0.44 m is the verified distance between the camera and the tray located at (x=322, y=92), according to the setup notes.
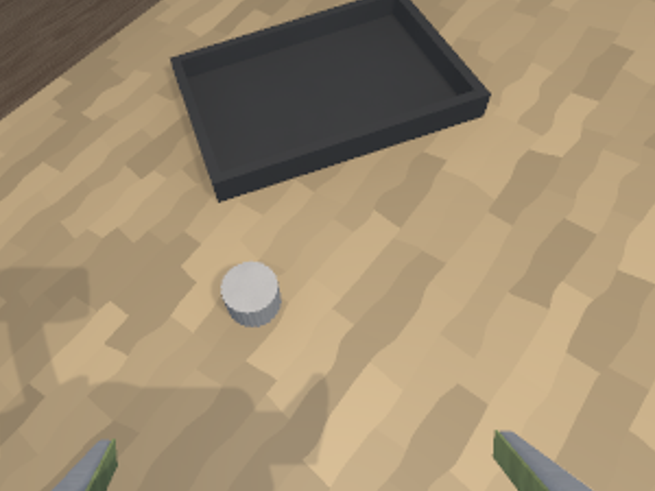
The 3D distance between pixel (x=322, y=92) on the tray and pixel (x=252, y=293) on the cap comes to 0.209 m.
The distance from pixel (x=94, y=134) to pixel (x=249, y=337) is 0.245 m.
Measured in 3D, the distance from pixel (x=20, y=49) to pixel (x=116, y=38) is 1.619 m.
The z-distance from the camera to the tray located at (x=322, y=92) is 0.44 m.
